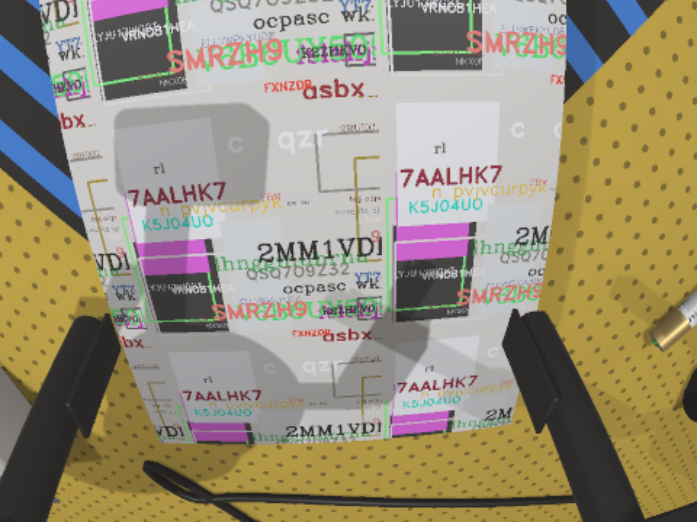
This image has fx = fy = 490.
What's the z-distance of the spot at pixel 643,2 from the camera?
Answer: 0.152 metres.
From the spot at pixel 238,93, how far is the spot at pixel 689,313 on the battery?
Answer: 0.241 metres.
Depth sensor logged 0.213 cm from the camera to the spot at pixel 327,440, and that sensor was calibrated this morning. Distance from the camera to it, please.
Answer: Roughly 0.213 metres. The 0.213 cm figure must have the wrong number or unit.
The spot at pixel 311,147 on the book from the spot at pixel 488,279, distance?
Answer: 0.081 metres.
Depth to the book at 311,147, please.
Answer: 0.148 metres.
